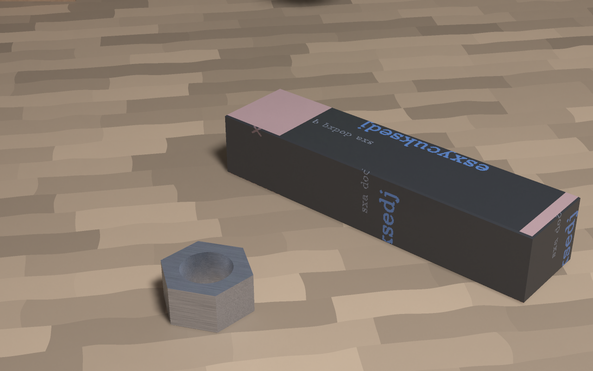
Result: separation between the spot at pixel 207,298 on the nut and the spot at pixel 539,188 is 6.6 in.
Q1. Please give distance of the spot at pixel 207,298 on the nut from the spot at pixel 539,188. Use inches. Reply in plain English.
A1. Between the spot at pixel 207,298 on the nut and the spot at pixel 539,188, the distance is 6.6 in.

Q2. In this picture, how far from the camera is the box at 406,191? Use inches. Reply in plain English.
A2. The distance from the camera to the box at 406,191 is 18.4 in.

